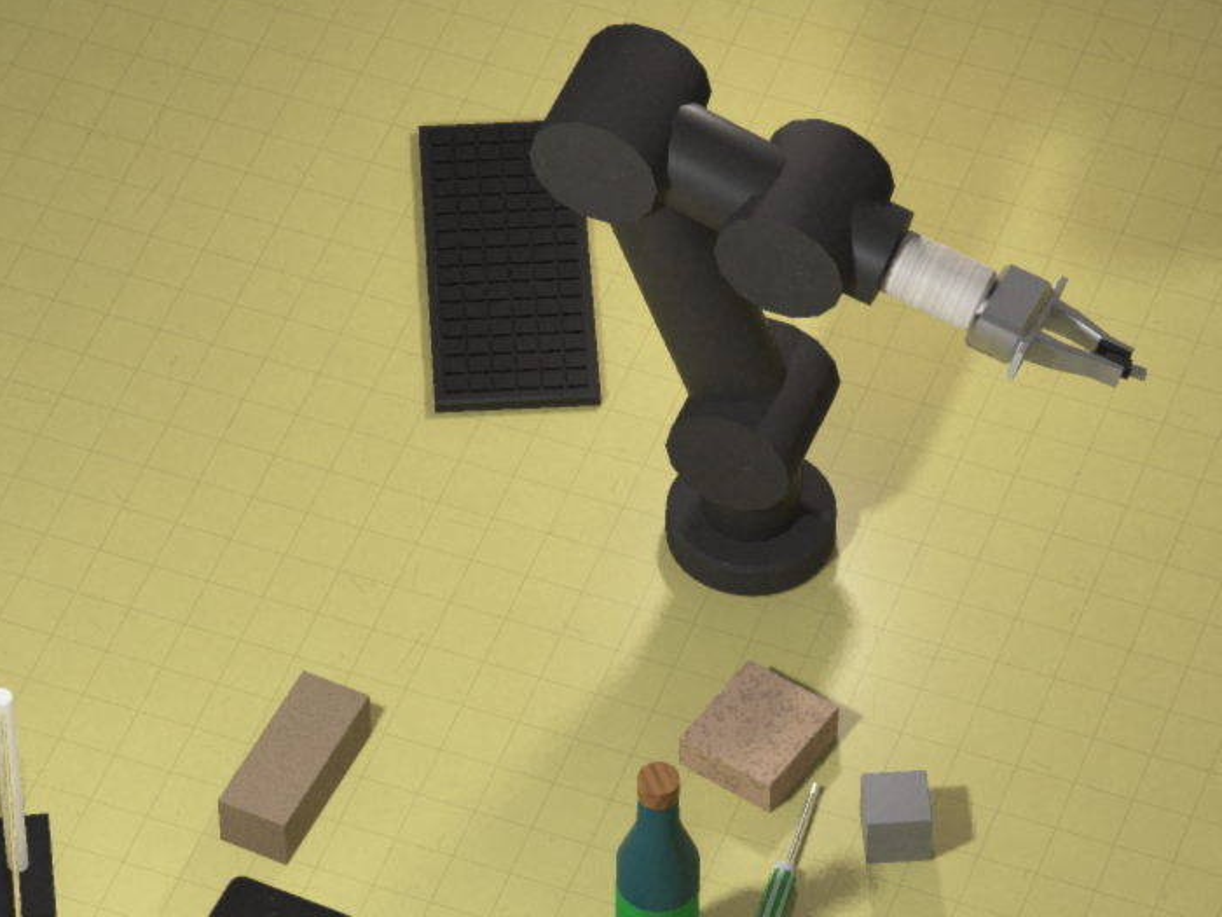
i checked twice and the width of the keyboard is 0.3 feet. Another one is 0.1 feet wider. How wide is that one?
0.4 feet
